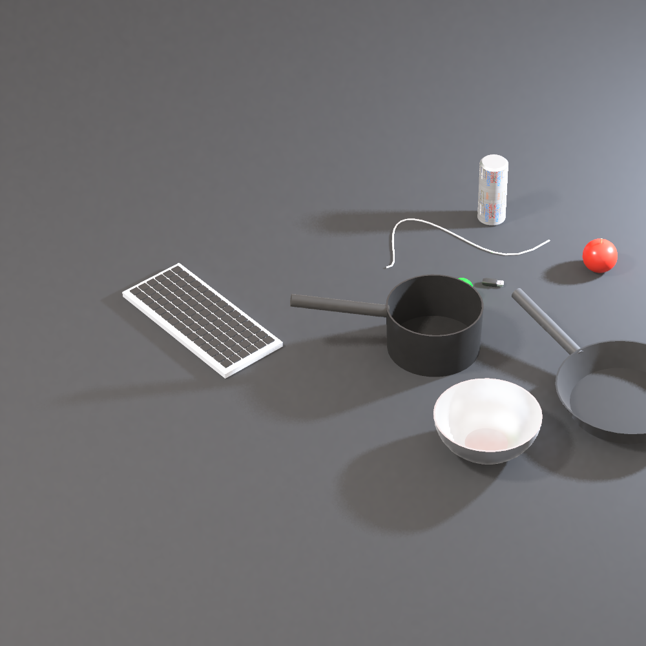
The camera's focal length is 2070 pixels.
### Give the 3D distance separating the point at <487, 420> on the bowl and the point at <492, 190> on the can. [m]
0.55 meters

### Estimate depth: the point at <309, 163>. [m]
4.1 meters

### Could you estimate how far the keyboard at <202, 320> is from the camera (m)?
3.71 meters

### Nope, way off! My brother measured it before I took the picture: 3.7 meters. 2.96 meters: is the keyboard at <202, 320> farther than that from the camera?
yep

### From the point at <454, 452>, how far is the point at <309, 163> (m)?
0.9 meters

